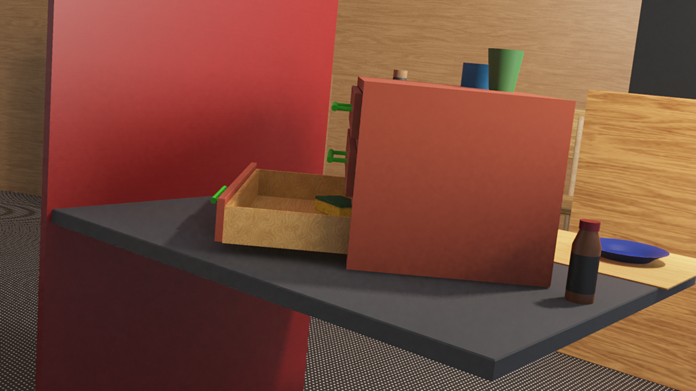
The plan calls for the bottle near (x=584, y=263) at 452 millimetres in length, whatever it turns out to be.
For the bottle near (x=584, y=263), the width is 41 millimetres.
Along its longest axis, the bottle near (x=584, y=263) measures 124 millimetres.
